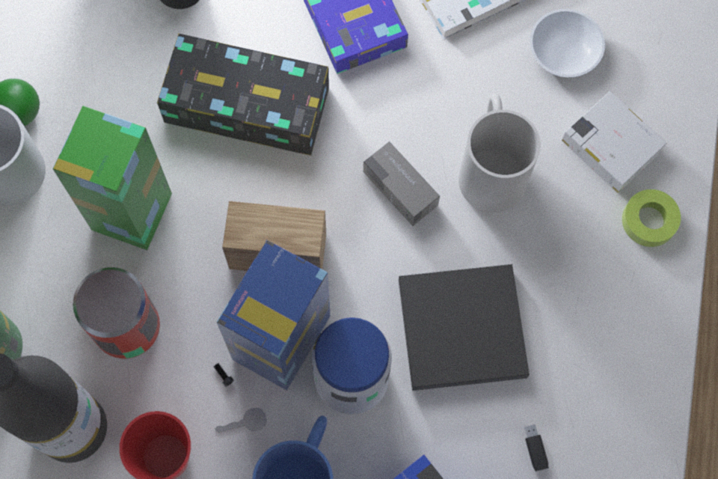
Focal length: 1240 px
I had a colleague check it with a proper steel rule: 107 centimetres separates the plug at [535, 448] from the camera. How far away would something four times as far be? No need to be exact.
428 centimetres
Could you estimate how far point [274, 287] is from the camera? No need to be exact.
97 centimetres
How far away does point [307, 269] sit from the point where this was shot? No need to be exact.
98 centimetres
